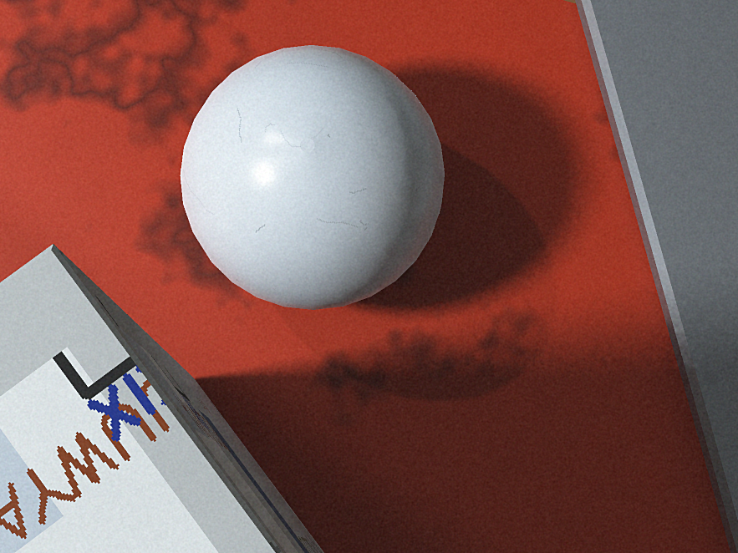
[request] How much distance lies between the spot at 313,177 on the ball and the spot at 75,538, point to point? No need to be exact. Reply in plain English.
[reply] Around 0.15 m.
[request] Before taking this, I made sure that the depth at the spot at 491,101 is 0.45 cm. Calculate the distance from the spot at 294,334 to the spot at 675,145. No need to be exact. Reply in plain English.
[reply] My estimate is 0.11 m.
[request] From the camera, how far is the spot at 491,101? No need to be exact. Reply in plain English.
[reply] I think there's been a mix-up: it looks like 0.45 m, not 0.45 cm.
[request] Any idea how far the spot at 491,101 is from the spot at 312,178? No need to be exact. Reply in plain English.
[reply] Roughly 0.09 m.
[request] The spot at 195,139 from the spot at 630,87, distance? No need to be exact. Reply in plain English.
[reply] Approximately 0.12 m.
